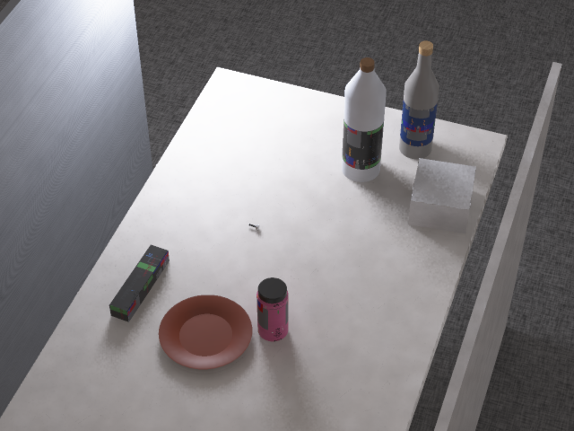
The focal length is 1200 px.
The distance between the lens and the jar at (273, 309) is 2.3 meters.
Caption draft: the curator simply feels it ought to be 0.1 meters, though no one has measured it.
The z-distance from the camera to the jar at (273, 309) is 2.3 meters.
